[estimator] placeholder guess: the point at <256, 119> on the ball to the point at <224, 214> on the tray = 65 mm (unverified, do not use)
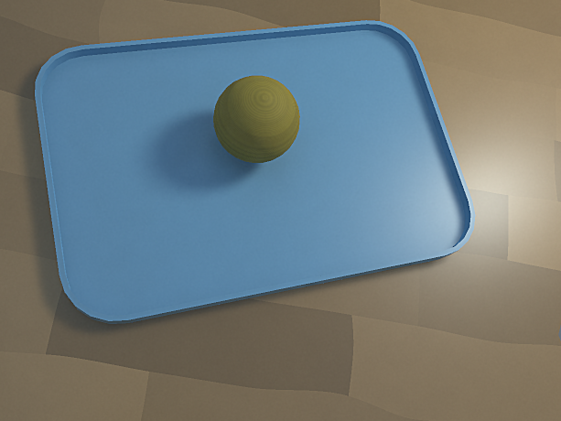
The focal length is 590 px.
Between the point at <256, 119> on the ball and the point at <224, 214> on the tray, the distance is 70 mm.
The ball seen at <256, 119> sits 360 mm from the camera.
